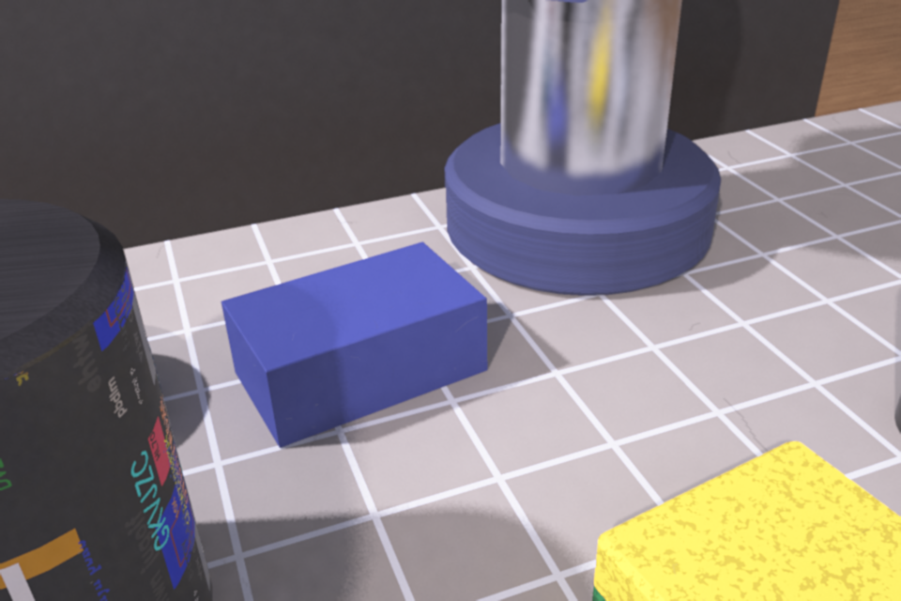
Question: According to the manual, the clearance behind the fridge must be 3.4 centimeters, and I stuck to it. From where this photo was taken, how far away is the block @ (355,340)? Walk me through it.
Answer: Real size ≈ 9.0 cm
Edge pixels: (238, 377), (486, 304)
Size in the image = √((486 - 238)² + (377 - 304)²) = 259 px
Focal length ≈ 870 px
Depth = focal length · real size / size in the image = 870 · 9.0 / 259 = 30.2 cm
